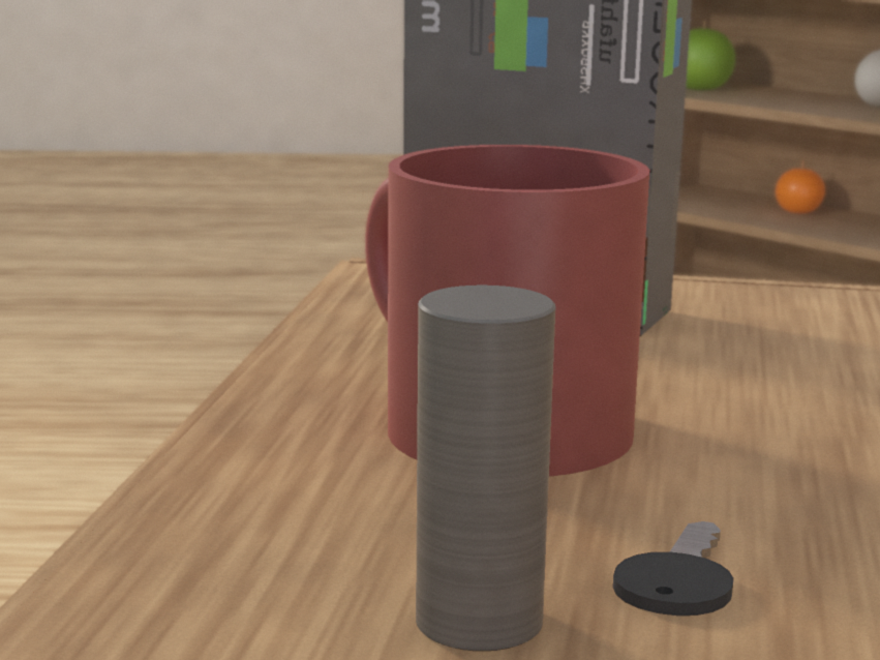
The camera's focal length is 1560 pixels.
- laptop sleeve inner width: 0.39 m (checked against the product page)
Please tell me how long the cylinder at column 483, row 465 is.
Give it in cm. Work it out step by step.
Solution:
Depth ~ 31.8 cm
Endpoints: (483, 651), (486, 286)
Size in the image = sqrt((486 - 483)**2 + (651 - 286)**2) = 365 px
Real size = depth * size in the image / focal length = 31.8 * 365 / 1560 = 7.4 cm
